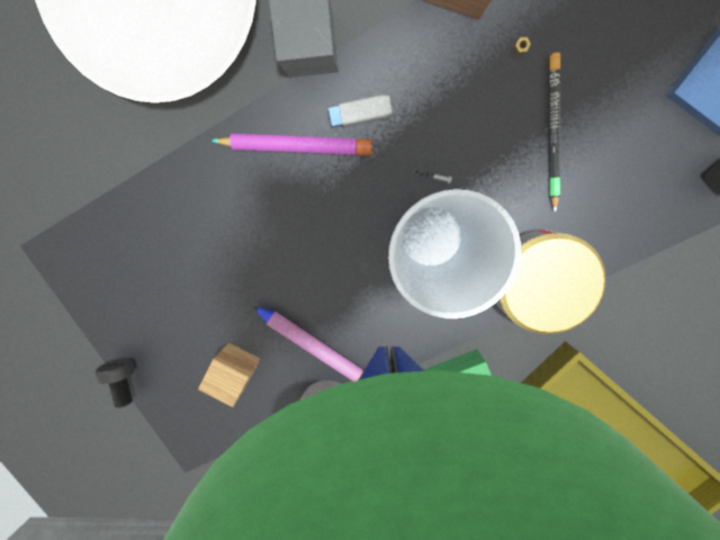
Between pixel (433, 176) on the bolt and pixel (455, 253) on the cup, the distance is 2.8 inches.
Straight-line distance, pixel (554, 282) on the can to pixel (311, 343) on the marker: 8.5 inches.
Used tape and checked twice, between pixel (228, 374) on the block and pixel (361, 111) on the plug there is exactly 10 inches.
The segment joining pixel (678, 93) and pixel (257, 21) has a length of 13.5 inches.
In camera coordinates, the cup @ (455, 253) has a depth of 12.8 inches.
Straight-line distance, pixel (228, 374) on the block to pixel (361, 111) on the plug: 10 inches.
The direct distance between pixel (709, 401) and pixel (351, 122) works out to 16.9 inches.
